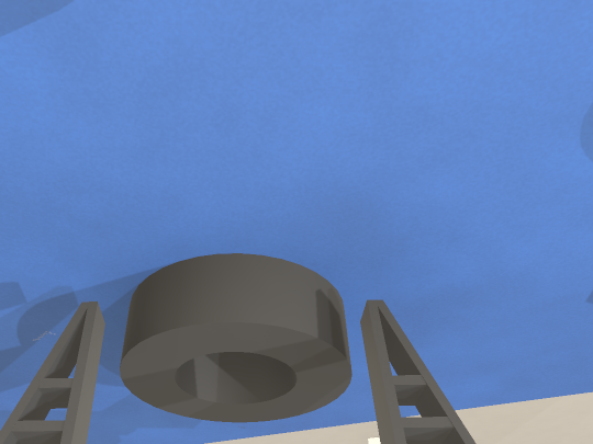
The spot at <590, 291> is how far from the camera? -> ~6.2 in.
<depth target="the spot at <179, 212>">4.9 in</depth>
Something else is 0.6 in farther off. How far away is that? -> 5.5 in.
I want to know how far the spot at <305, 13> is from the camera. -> ~3.5 in.
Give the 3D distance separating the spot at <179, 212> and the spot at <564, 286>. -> ~4 in.
